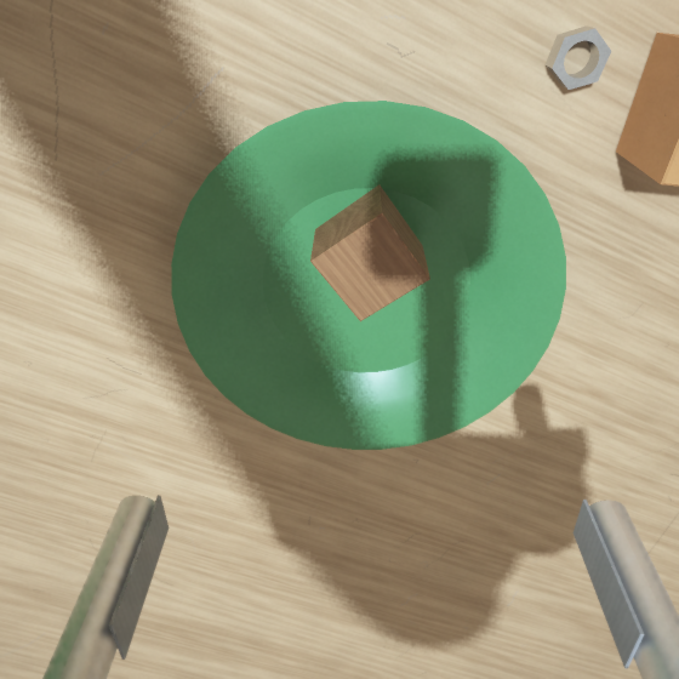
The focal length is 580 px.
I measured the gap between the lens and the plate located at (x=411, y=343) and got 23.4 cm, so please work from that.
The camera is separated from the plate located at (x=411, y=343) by 23.4 cm.
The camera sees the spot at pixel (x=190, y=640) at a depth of 36.3 cm.
